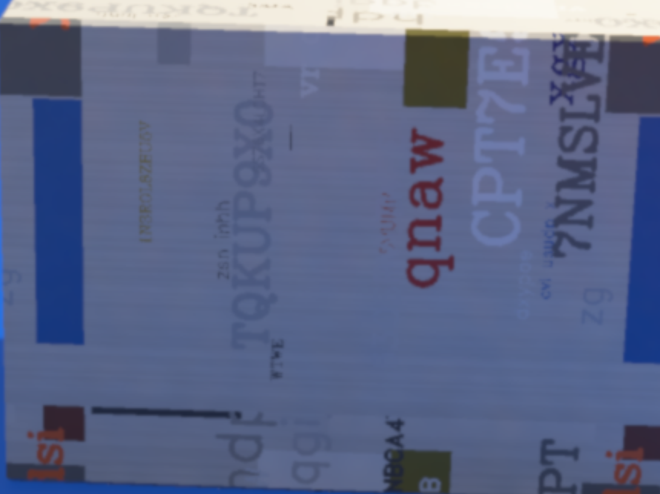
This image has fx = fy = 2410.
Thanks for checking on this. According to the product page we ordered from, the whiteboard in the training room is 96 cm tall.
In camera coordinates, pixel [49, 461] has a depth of 38 cm.
